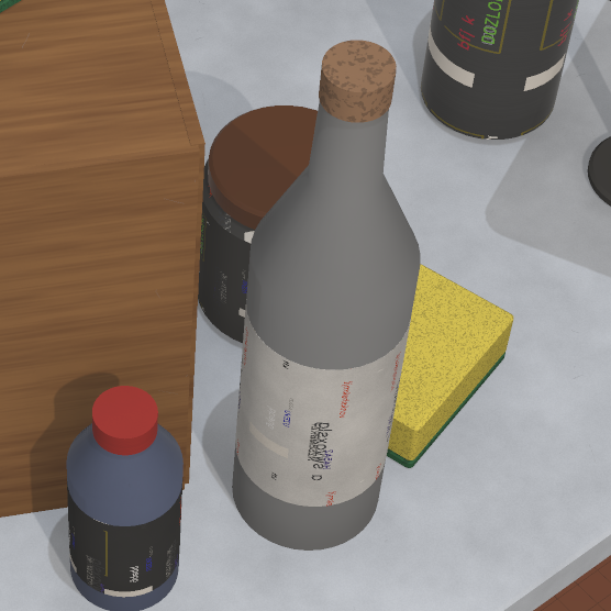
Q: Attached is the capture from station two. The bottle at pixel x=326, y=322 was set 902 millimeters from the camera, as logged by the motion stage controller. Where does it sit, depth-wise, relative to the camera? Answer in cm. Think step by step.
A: Depth ~ 90.2 cm (given)
So the depth is 90.2 cm.
